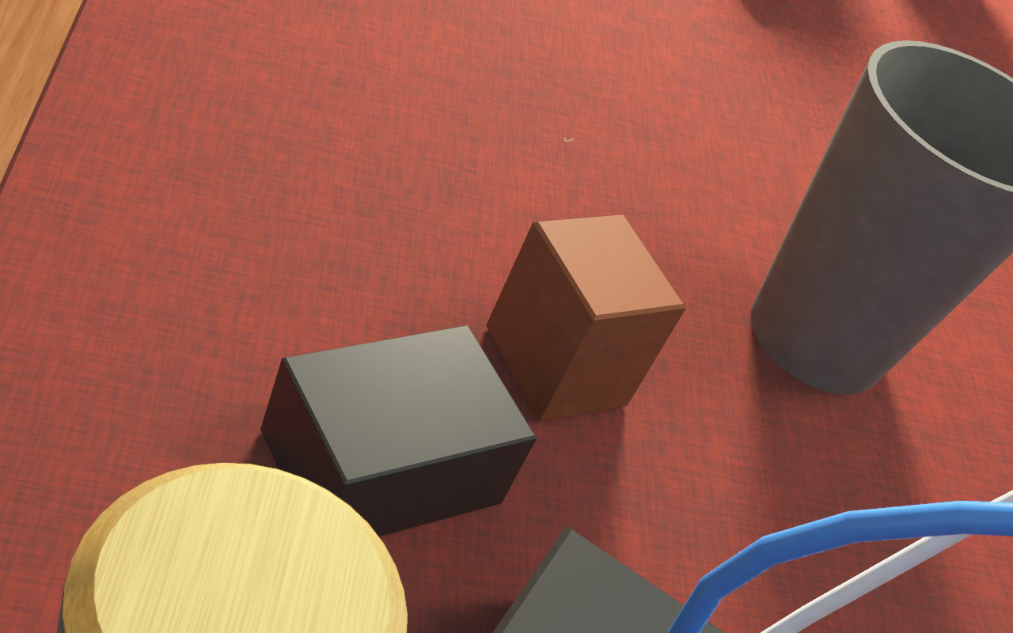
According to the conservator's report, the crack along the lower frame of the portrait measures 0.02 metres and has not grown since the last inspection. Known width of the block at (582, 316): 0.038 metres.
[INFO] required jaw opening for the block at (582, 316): 0.038 metres
